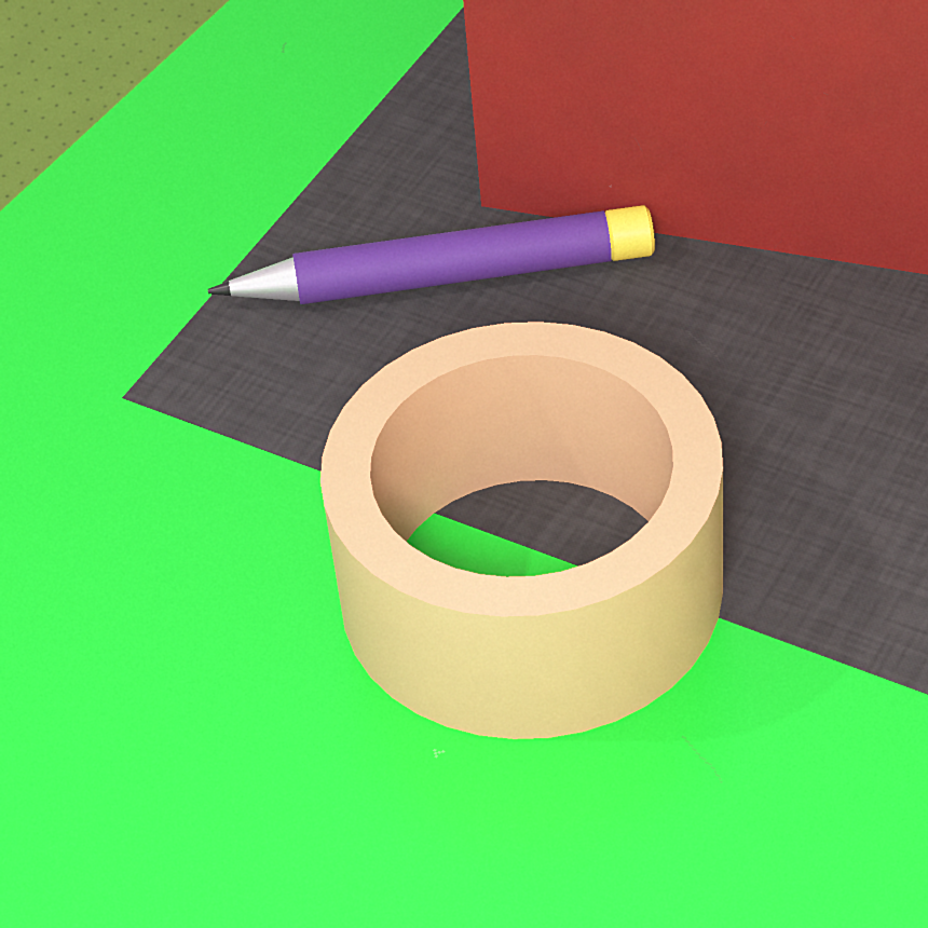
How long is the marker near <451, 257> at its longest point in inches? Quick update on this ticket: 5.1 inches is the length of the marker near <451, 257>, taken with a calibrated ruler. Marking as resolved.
5.1
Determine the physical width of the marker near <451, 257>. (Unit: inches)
0.6
